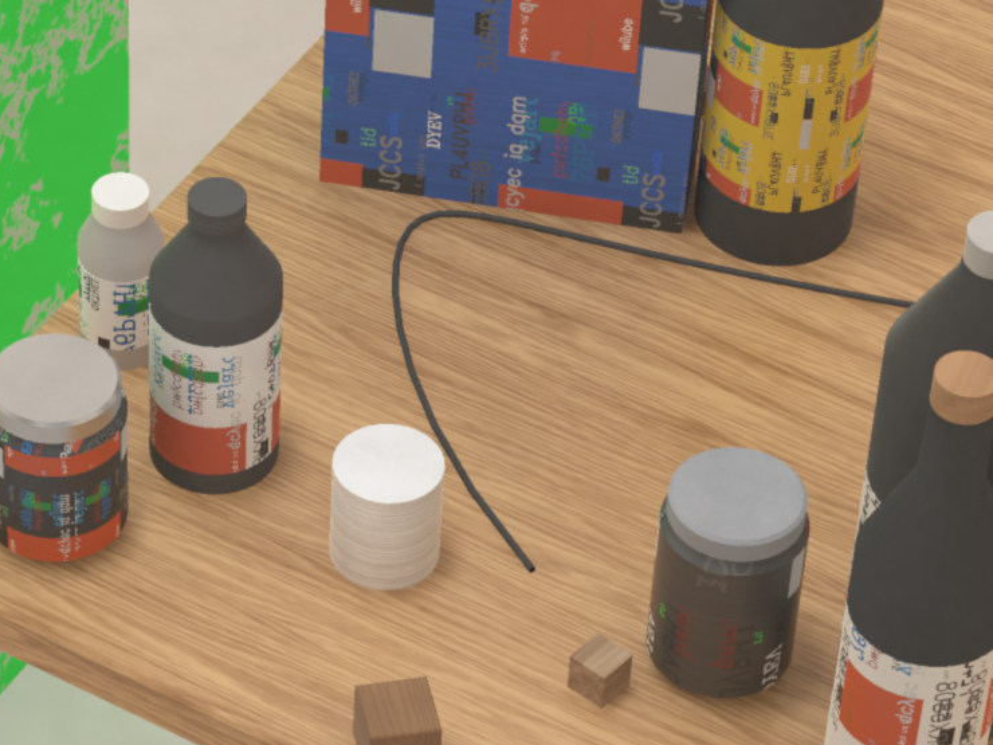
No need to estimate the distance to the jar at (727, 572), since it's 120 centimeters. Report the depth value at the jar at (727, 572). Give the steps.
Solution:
Distance from the camera = 120.0 cm (your figure)
There's nothing to calculate: the depth is 120.0 cm.
